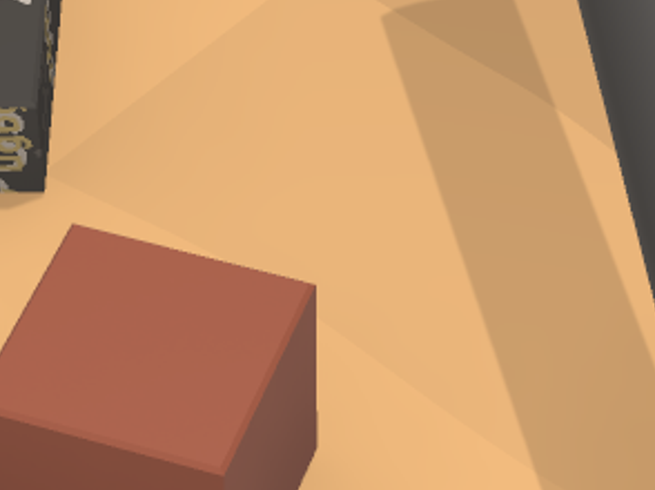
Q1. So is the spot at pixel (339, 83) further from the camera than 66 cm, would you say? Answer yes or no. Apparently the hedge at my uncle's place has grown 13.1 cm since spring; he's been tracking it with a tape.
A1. no

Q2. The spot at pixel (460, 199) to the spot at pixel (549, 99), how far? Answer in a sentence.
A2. It comes to 2.8 cm.

